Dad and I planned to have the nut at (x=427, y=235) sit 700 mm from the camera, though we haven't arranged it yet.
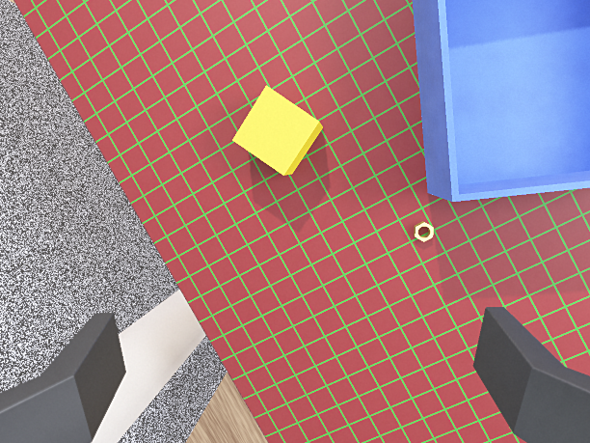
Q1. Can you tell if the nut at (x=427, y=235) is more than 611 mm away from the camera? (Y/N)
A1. N

